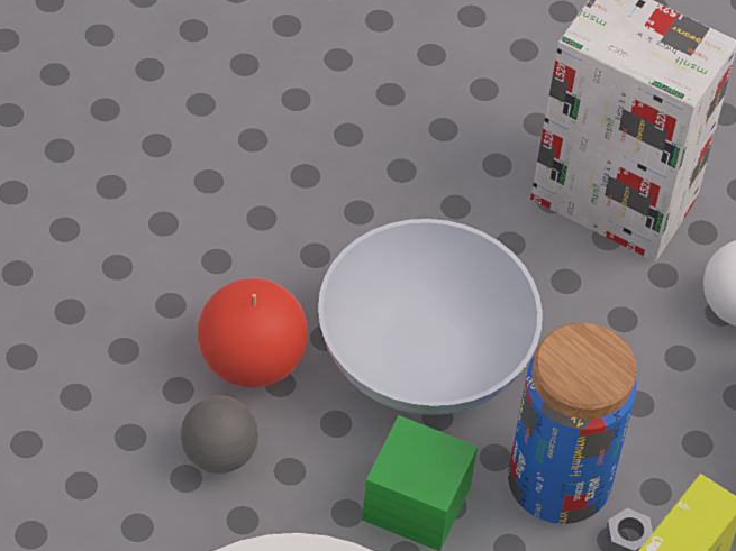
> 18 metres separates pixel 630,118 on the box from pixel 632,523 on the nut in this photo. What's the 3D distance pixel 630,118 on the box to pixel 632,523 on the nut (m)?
I think there's been a mix-up: it looks like 0.25 metres, not 18 metres.
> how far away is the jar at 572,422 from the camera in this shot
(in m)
~1.64 metres
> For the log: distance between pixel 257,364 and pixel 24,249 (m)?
~0.19 metres
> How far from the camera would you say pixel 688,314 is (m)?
~1.83 metres
